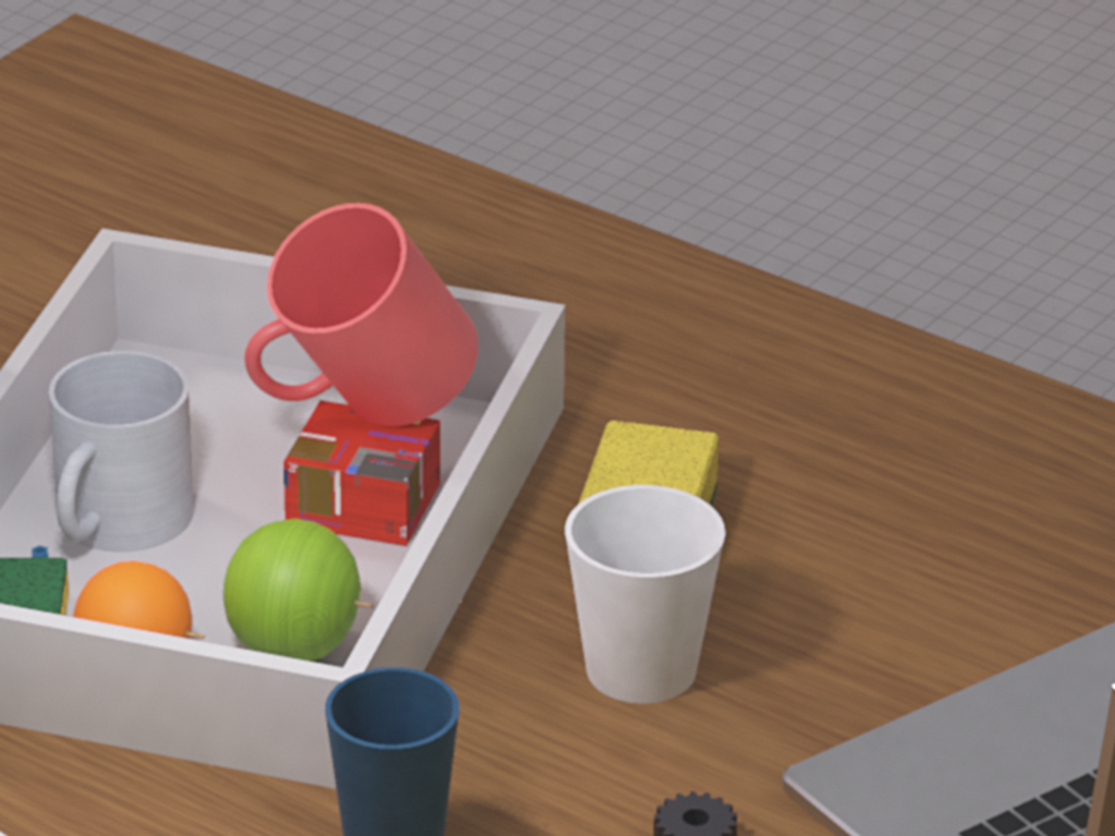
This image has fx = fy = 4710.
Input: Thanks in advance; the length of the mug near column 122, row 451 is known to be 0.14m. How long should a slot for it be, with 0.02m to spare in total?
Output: 0.16m
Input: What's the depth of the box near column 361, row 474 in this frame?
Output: 3.22m
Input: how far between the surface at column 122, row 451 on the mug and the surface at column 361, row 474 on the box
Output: 0.17m
